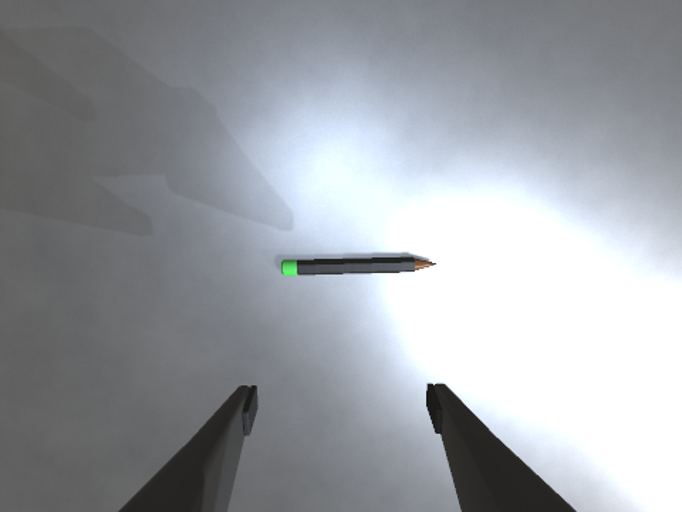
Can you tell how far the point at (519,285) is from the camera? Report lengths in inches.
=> 10.7 in.
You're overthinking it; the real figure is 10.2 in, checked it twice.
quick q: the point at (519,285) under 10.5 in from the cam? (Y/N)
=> Y.
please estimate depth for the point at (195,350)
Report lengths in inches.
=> 10.3 in.
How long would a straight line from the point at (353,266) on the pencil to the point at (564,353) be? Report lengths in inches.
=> 5.4 in.
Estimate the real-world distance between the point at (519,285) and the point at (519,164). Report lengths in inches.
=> 2.6 in.
